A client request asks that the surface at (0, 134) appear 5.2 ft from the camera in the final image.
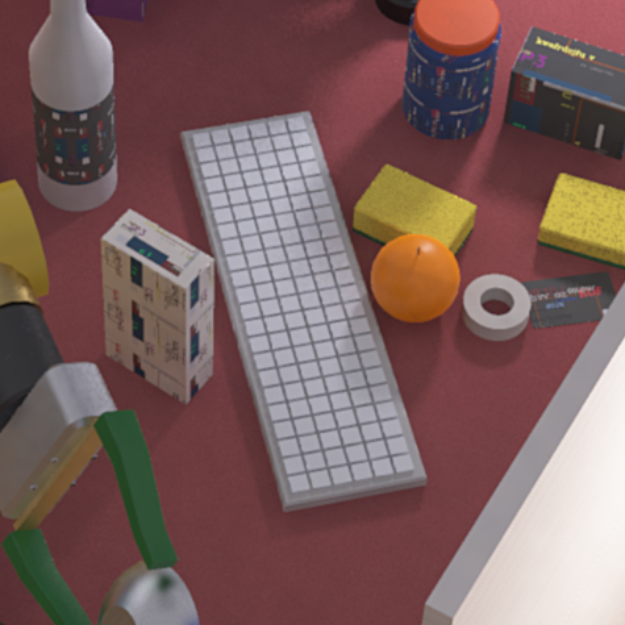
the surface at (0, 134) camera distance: 8 ft
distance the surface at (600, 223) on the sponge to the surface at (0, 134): 1.9 ft
